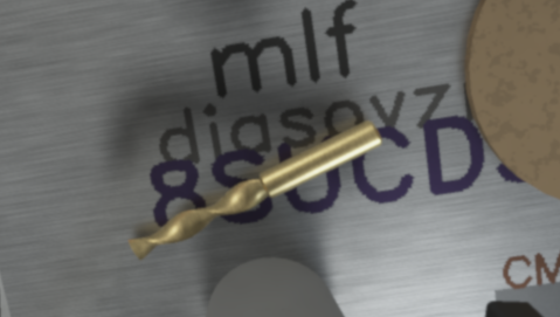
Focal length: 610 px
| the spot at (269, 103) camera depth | 20 centimeters. |
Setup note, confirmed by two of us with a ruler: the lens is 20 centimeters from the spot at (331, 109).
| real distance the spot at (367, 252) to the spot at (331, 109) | 5 centimeters. |
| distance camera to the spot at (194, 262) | 21 centimeters. |
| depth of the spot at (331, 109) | 20 centimeters. |
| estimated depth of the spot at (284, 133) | 20 centimeters. |
